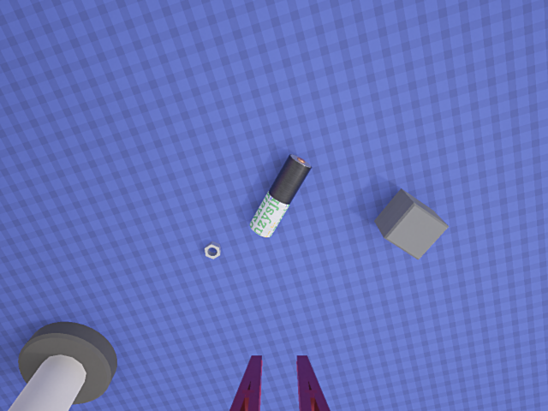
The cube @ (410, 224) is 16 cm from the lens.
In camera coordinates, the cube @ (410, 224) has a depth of 16 cm.
